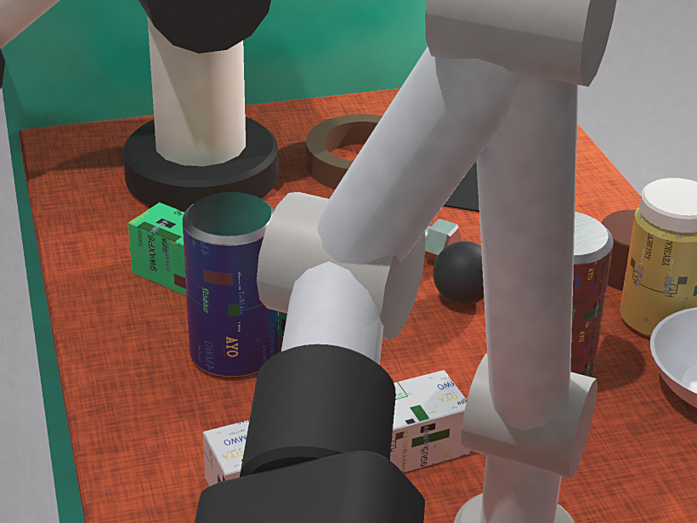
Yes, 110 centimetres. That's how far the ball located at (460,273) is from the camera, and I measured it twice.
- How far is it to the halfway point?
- 55 centimetres
